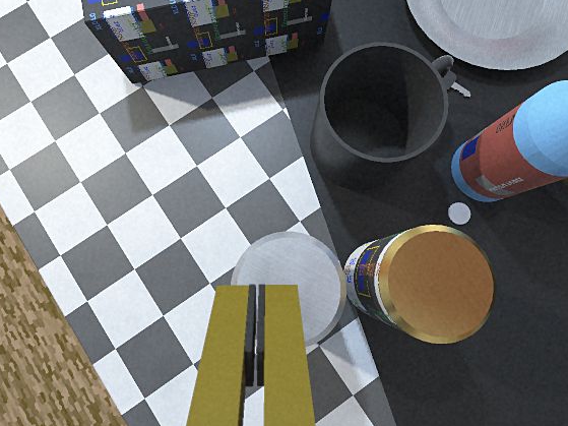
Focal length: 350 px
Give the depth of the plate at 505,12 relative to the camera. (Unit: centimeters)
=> approx. 36 centimetres
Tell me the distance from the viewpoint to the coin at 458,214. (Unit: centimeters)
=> approx. 33 centimetres
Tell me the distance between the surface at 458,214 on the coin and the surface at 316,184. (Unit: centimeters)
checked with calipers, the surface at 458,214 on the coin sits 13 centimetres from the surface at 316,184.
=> 13 centimetres
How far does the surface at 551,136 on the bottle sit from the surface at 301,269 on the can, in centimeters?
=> approx. 17 centimetres
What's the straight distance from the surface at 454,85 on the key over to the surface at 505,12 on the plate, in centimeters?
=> approx. 9 centimetres
